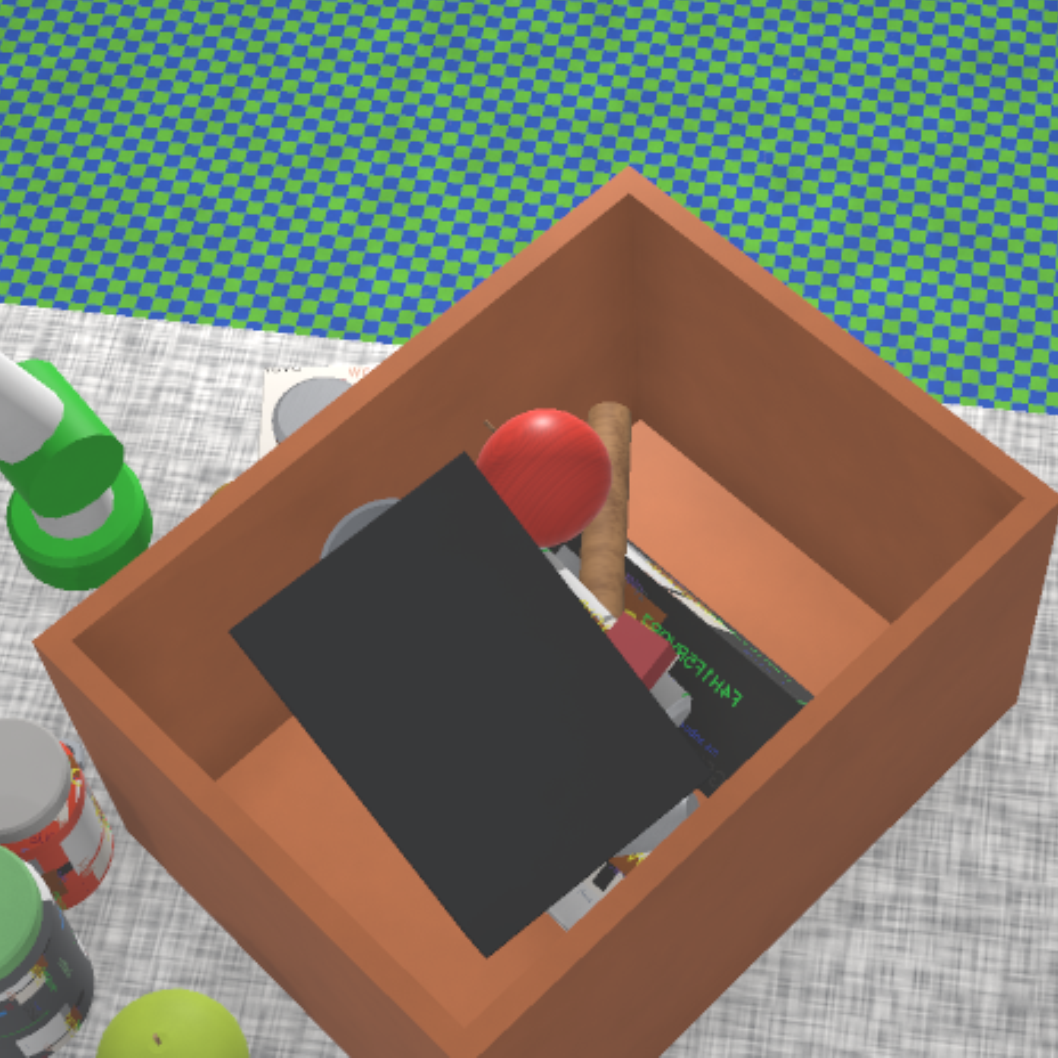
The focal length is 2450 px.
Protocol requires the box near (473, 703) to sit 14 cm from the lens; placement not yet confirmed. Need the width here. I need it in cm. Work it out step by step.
Distance from the camera: about 108.6 cm
Opposite edges: (356, 795), (590, 615)
Size in pixels = sqrt((590 - 356)^2 + (795 - 615)^2) = 295 px
Real size = distance from the camera * size in pixels / focal length = 108.6 * 295 / 2450 = 13.1 cm
